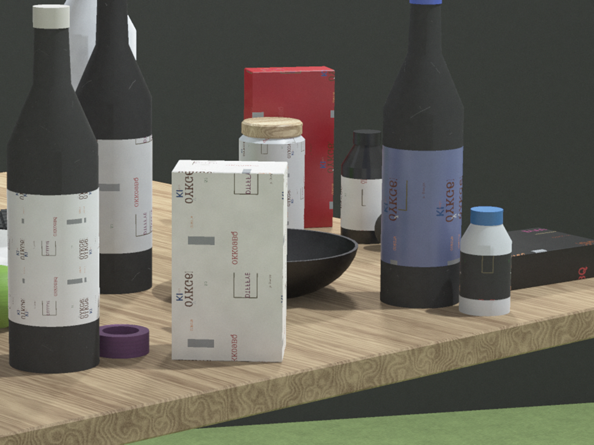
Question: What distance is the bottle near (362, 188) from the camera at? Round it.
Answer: Somewhere near 2.5 m.

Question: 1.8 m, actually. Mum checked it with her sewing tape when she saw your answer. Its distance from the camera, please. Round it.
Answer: Depth: 1.8 m.

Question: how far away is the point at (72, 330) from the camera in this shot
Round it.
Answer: That's 1.4 m.

